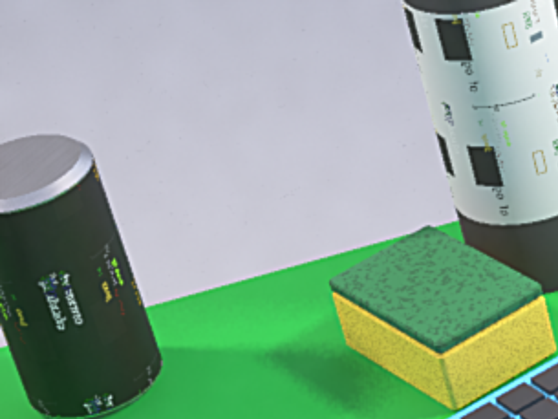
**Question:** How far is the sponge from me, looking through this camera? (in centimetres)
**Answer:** about 123 cm

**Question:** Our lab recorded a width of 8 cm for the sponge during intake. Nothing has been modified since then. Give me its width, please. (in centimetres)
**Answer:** 8 cm

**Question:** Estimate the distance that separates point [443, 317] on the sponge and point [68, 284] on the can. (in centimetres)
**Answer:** about 17 cm

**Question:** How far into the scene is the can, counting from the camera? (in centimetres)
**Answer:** about 122 cm

